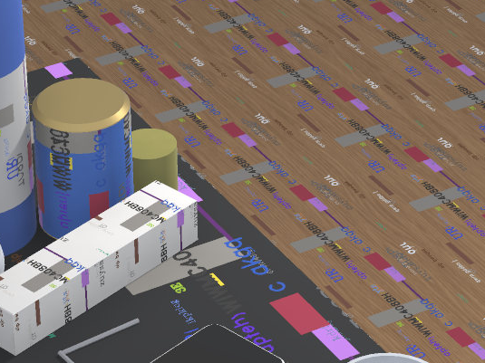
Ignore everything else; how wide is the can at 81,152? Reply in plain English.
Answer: The can at 81,152 measures 0.07 metres across.
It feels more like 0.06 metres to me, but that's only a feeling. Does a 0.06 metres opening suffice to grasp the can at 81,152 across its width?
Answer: No.
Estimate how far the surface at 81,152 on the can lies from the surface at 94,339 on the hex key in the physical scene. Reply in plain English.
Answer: The segment joining the surface at 94,339 on the hex key and the surface at 81,152 on the can has a length of 0.15 metres.
